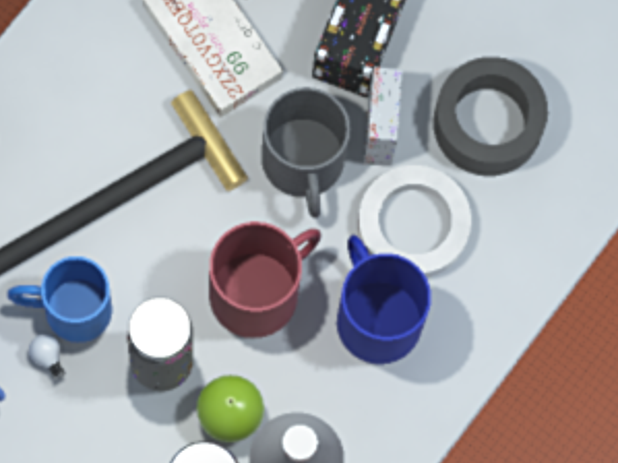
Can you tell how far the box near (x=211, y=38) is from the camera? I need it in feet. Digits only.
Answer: 9.2
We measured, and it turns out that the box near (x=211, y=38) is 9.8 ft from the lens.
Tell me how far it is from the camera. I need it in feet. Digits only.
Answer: 9.8
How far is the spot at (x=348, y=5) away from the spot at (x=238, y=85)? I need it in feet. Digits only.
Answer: 0.5
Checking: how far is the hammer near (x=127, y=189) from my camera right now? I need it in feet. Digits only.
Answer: 9.6
